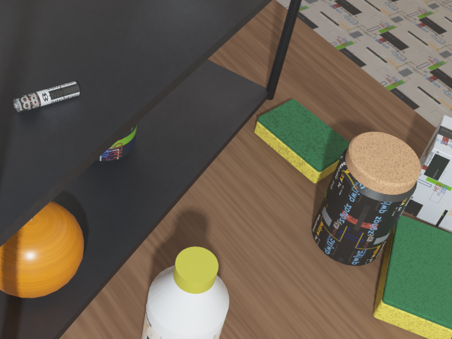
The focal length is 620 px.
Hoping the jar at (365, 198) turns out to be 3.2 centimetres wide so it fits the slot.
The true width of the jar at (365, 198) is 7.1 centimetres.
